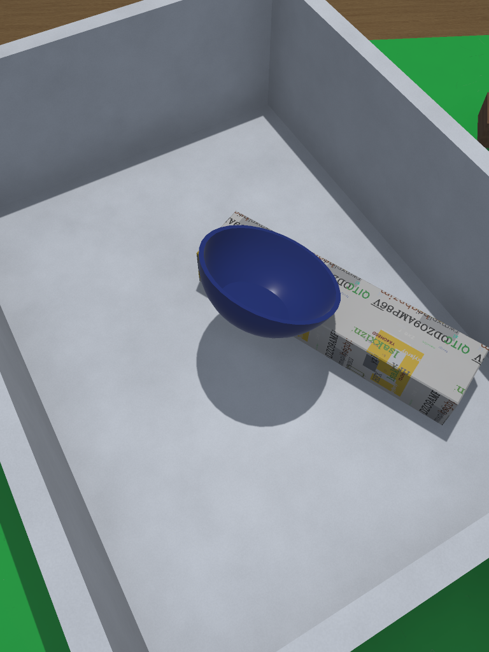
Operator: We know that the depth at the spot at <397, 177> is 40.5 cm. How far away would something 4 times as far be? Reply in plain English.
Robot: That comes to 162 cm.
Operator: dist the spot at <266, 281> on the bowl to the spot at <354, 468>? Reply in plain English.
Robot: Straight line: 12.7 cm.
